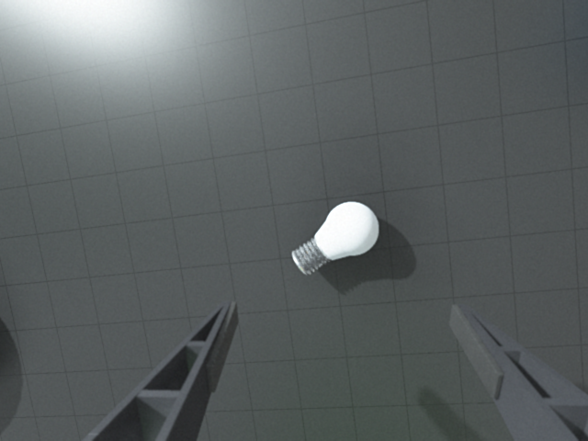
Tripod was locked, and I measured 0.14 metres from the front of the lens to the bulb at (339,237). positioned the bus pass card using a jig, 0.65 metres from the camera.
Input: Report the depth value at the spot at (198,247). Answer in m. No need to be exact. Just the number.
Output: 0.17
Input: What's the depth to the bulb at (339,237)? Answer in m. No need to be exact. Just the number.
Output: 0.14
